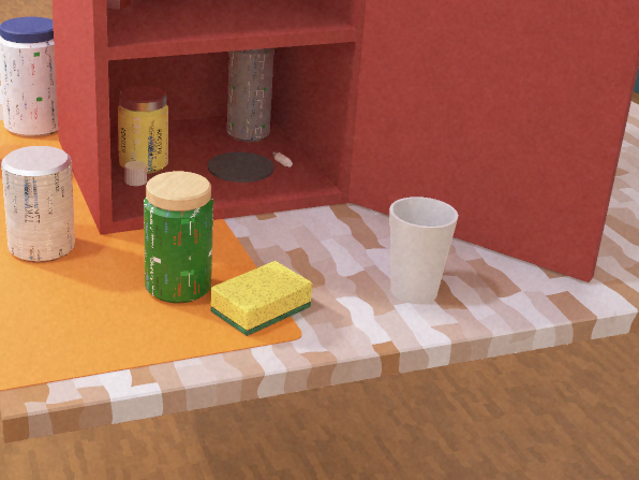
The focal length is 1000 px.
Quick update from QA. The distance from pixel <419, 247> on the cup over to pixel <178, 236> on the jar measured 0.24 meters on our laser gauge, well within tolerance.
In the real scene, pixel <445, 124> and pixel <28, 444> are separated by 1.14 meters, point to point.
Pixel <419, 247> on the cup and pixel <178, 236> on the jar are 0.24 meters apart.
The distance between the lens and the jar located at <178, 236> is 0.97 meters.
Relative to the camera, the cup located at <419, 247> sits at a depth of 1.01 meters.
